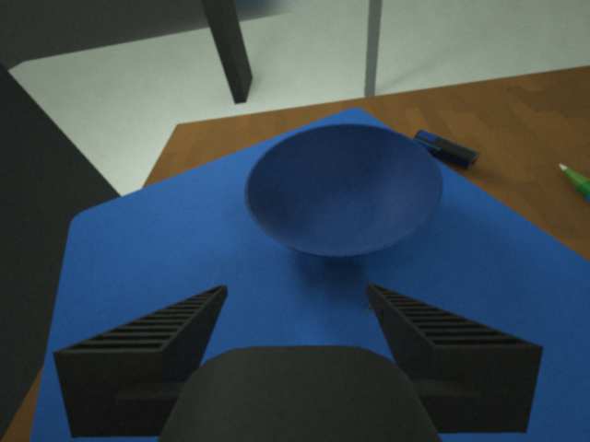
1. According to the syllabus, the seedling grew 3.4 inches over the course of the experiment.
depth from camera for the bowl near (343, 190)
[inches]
About 11.6 inches from the camera.
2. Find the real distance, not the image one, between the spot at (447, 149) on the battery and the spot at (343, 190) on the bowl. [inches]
approx 4.9 inches
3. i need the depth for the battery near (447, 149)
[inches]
Roughly 11.6 inches from the viewpoint.
